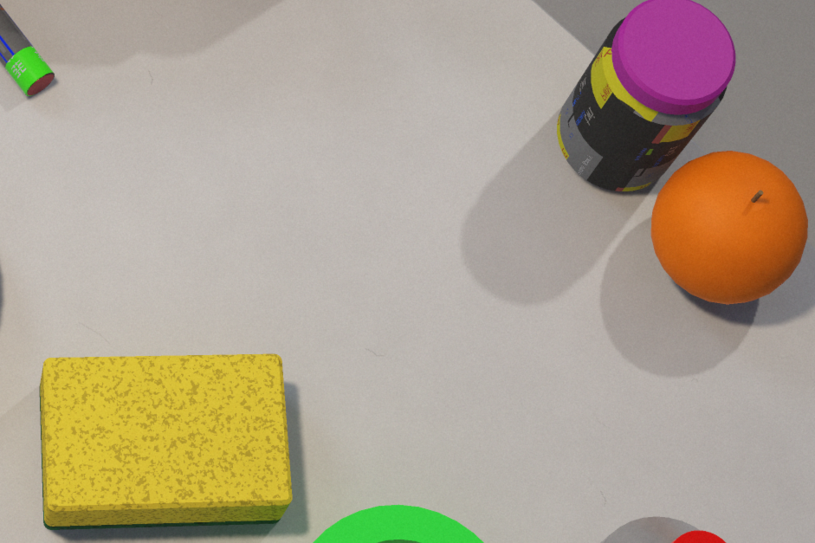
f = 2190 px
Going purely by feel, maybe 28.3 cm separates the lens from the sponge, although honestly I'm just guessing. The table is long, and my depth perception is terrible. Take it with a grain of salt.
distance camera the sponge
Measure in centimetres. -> 102.2
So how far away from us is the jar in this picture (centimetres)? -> 104.8
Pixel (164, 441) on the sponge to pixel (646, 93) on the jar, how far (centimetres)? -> 28.4
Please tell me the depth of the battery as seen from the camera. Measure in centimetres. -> 111.4
